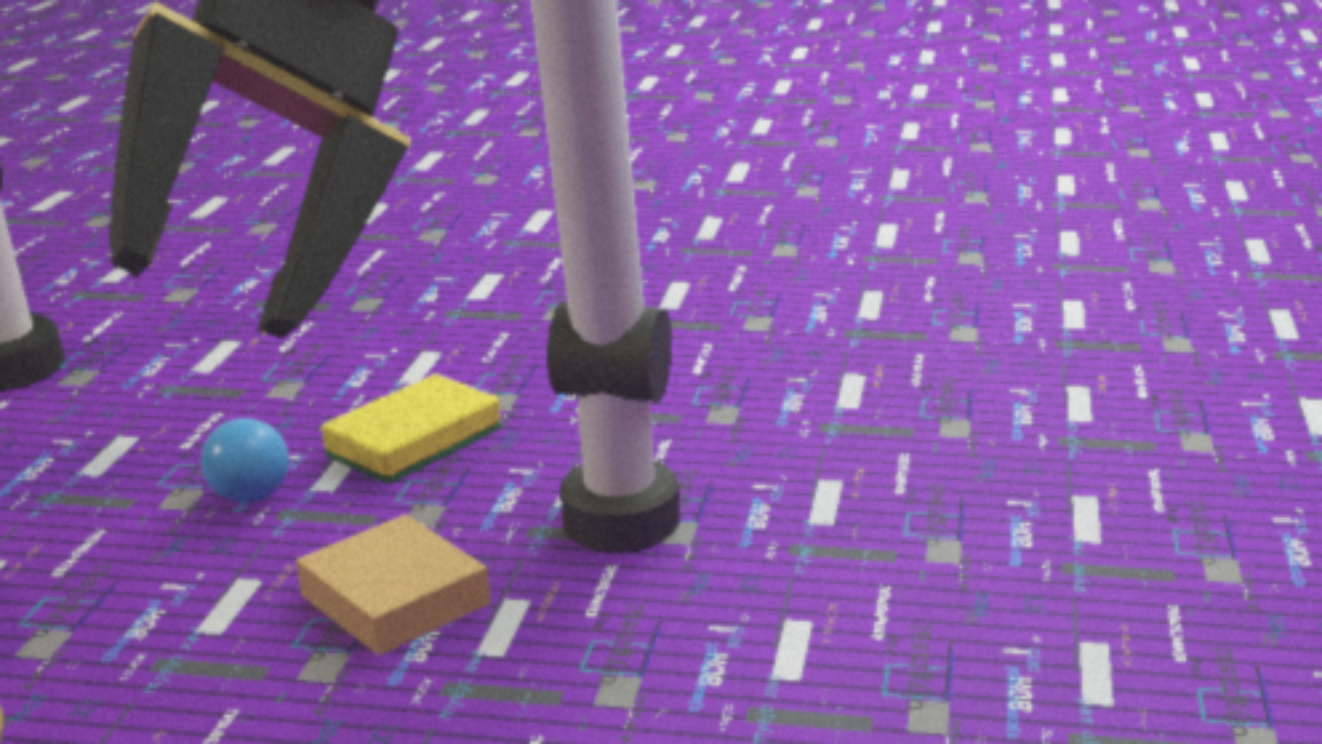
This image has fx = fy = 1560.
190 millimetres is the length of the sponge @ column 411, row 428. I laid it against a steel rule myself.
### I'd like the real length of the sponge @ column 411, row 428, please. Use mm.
190 millimetres

